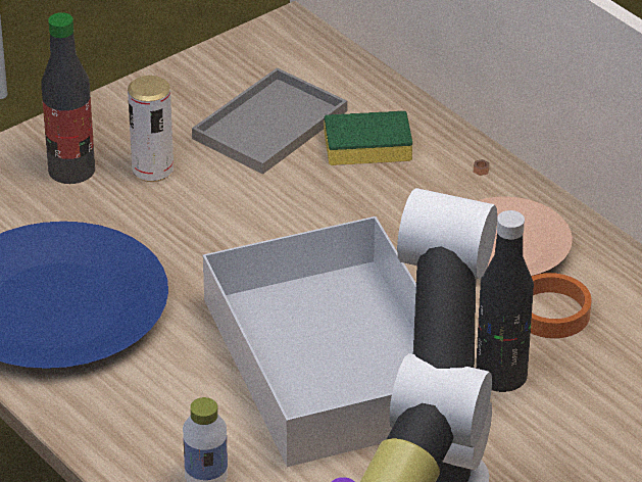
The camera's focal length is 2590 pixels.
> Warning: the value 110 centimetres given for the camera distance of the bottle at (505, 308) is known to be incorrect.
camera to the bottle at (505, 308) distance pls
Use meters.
2.9 m
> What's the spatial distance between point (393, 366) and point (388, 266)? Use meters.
0.15 m
